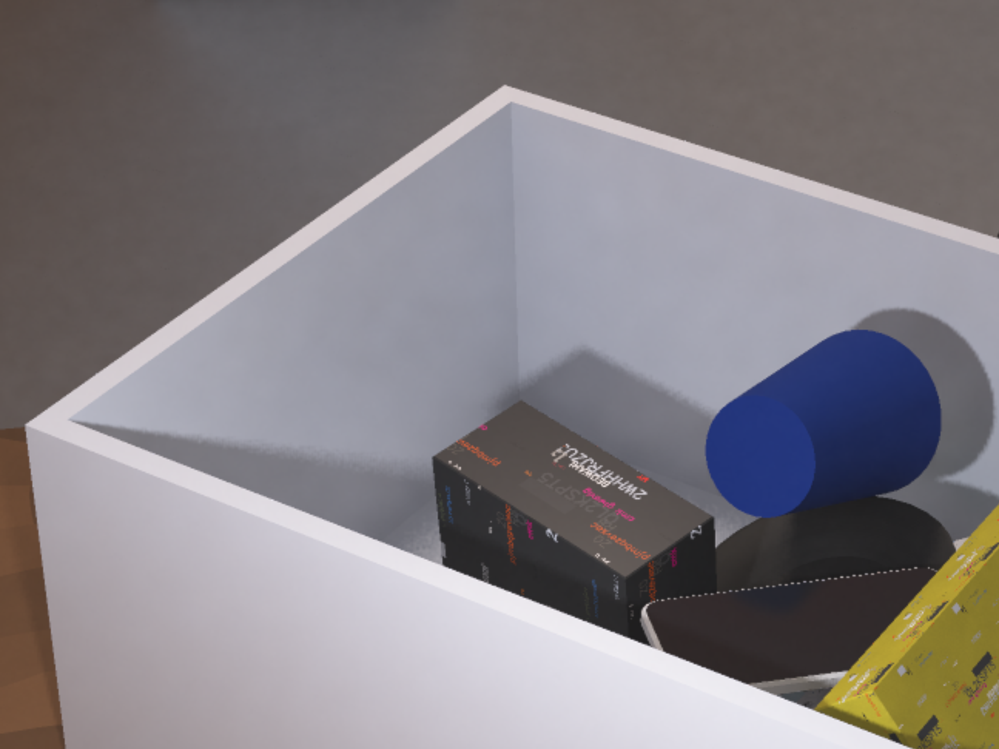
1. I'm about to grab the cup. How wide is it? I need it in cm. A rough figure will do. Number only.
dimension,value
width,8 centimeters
8
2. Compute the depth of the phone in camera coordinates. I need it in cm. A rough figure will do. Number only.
155
